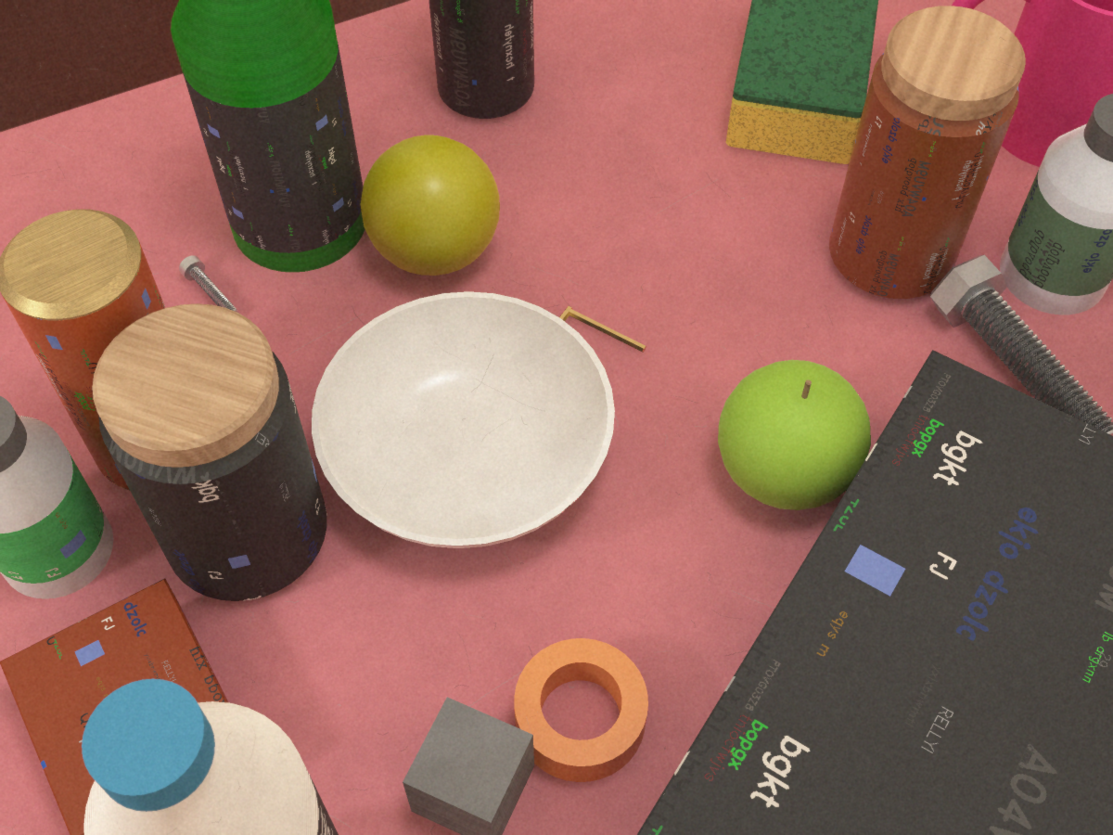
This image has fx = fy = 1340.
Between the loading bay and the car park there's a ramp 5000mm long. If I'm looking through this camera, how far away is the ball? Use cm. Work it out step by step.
Real span: about 6.5 cm
Edges: (361, 205), (499, 205)
Span in the image = 499 - 361 = 138 px
Depth = focal length * real span / span in the image = 1340 * 6.5 / 138 = 63.1 cm
